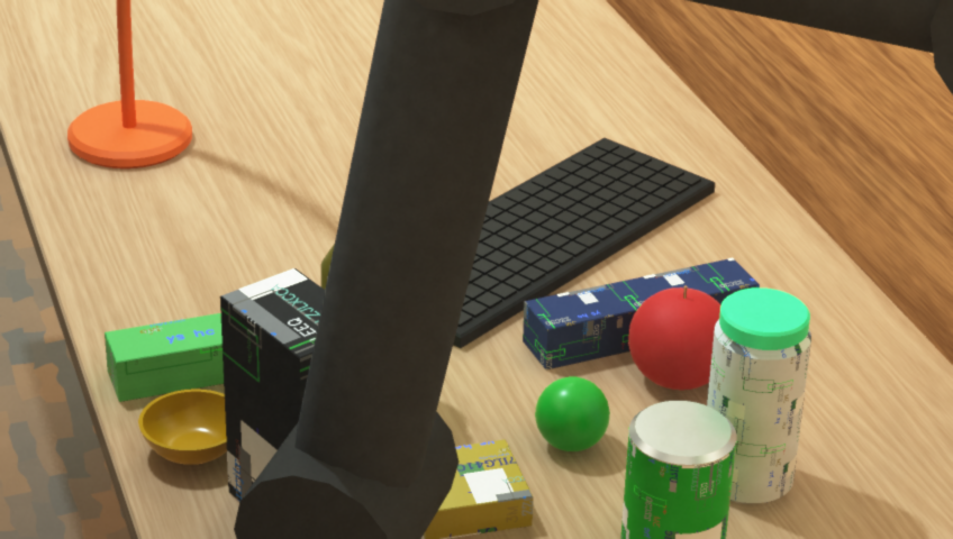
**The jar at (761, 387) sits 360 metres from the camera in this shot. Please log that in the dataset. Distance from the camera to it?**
Roughly 1.52 metres. The 360 metres figure must have the wrong number or unit.

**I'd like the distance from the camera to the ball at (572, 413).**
Estimated at 1.6 metres.

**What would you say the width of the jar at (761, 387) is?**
Somewhere near 0.07 metres.

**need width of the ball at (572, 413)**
roughly 0.06 metres

